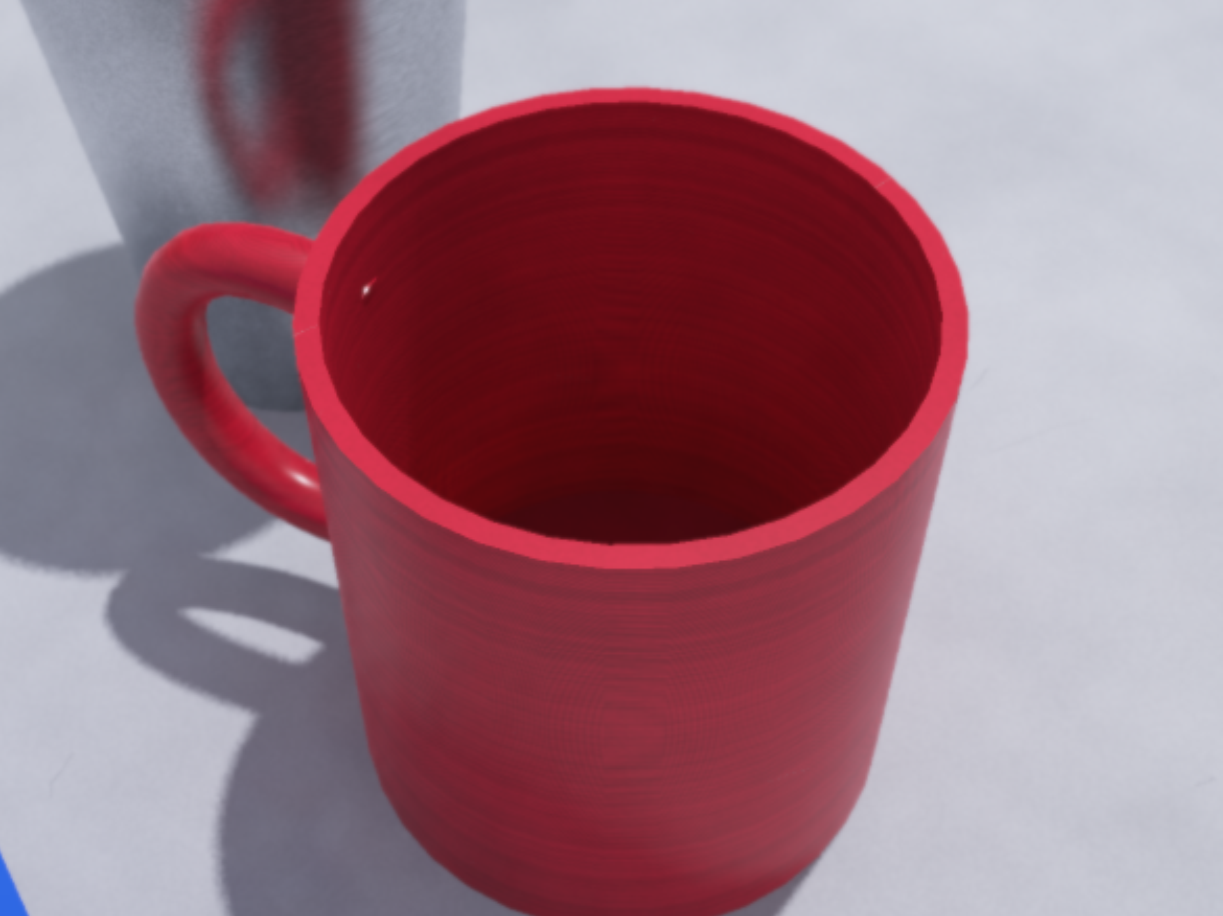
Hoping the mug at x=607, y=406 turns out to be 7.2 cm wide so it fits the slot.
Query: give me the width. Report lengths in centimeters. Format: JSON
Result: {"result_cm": 8.8}
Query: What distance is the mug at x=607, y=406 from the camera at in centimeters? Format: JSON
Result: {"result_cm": 27.4}
